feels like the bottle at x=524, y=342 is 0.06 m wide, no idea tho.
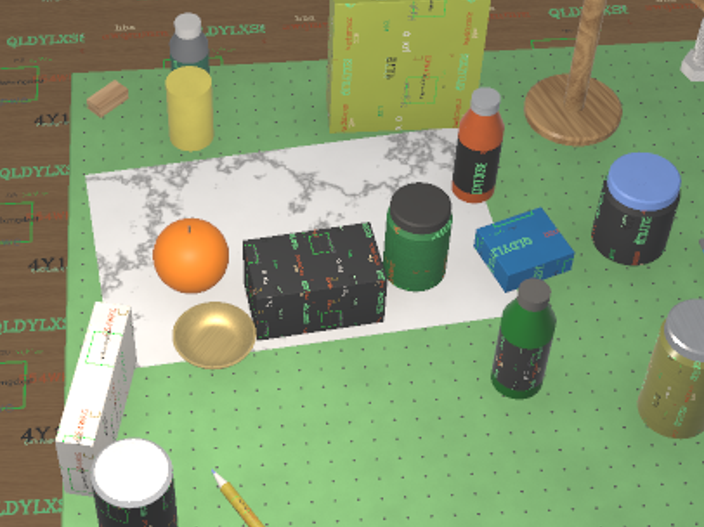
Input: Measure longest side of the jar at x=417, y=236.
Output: 0.12 m.
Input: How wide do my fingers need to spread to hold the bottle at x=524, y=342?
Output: 0.05 m.
